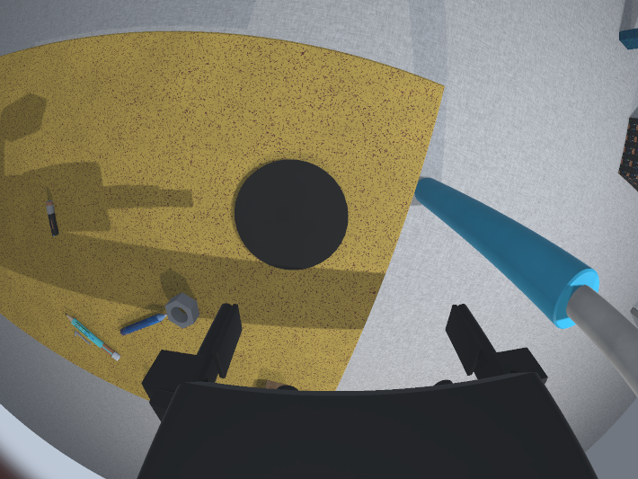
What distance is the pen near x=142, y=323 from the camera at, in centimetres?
roughly 29.4 centimetres

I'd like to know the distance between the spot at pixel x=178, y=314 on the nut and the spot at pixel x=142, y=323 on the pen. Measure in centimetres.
roughly 6 centimetres

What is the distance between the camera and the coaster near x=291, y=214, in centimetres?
roughly 24.8 centimetres

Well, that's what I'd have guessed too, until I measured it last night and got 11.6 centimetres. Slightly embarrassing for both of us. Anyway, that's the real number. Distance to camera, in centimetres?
11.6 centimetres

